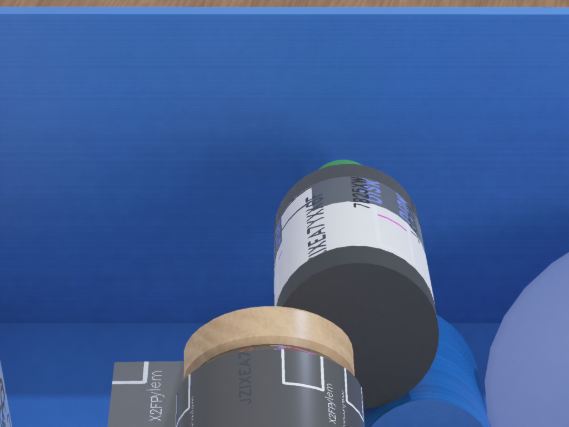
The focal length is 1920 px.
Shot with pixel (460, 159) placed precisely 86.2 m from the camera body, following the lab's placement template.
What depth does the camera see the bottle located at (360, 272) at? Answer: 68.9 cm
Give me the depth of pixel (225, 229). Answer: 88.3 cm
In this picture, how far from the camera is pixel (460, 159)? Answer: It looks closer to 86.2 cm, so I'd double-check that 86.2 m.
